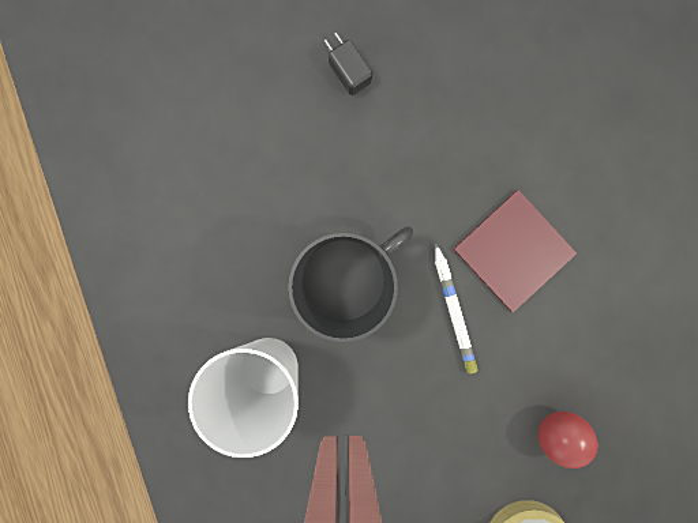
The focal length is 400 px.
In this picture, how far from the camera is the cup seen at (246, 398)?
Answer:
40.6 cm
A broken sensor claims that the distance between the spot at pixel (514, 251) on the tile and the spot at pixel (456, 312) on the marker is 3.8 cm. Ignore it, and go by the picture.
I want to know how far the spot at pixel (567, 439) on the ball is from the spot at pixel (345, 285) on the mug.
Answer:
26.1 cm
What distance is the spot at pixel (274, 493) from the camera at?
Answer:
43.4 cm
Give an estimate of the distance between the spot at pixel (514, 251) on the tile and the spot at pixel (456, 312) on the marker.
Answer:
9 cm
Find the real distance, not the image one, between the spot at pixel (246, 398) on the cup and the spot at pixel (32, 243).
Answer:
124.3 cm
